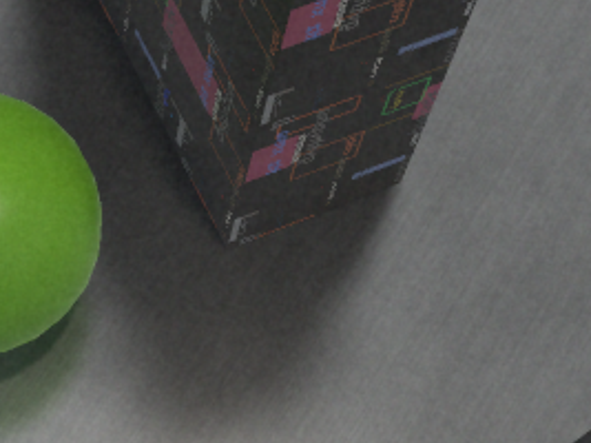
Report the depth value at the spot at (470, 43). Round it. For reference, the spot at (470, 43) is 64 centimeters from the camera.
64 centimeters
